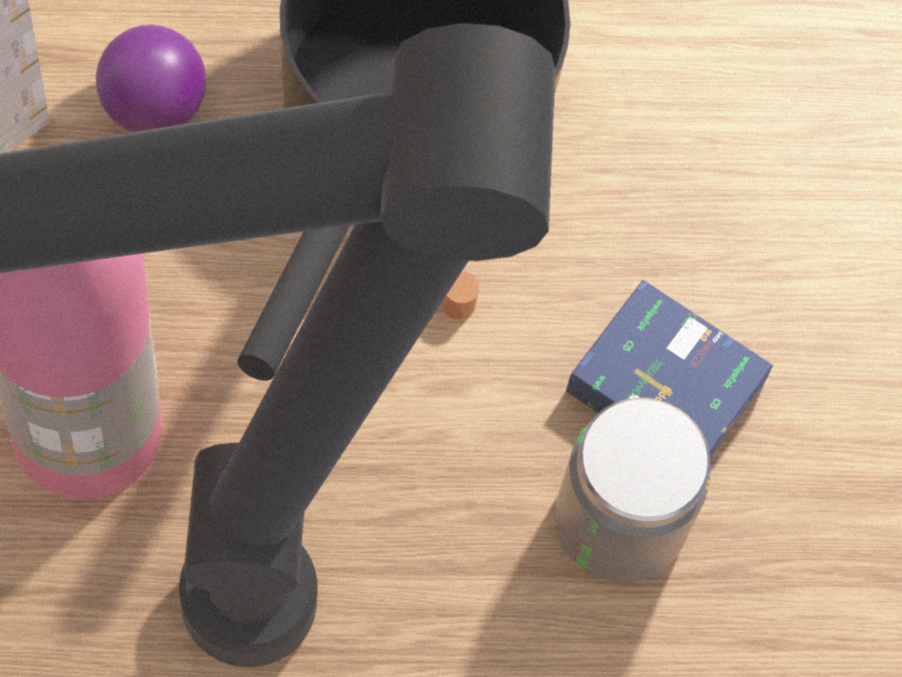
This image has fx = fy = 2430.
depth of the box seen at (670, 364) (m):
1.4
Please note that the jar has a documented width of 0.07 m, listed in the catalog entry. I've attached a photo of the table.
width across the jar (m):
0.07
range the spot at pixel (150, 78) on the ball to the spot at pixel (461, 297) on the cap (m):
0.21
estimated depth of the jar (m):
1.22
